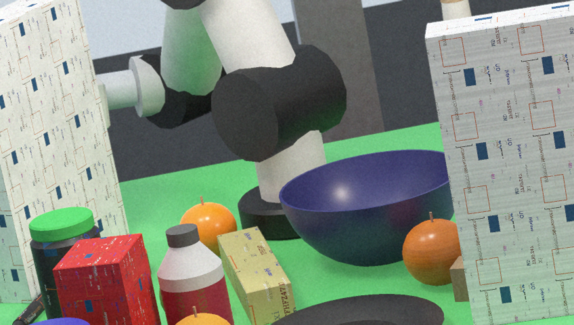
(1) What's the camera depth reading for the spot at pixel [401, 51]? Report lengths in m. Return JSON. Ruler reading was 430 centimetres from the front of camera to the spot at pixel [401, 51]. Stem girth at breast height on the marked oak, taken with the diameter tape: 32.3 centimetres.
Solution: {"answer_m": 4.3}
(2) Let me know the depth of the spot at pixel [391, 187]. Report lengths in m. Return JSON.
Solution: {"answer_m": 1.62}
